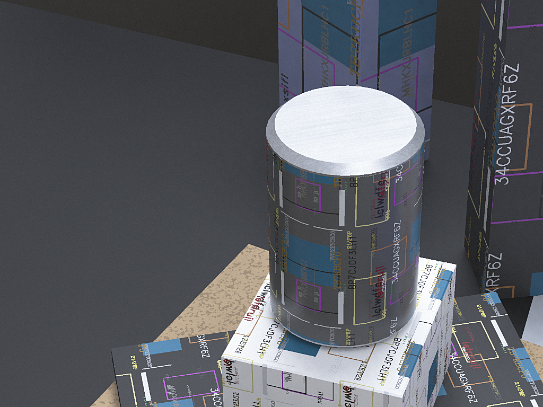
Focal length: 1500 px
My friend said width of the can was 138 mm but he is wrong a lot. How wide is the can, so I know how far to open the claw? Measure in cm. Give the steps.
Depth ~ 71.2 cm
Edge pixels: (268, 217), (420, 217)
Size in the image = 420 - 268 = 152 px
Actual size = depth * size in the image / focal length = 71.2 * 152 / 1500 = 7.2 cm
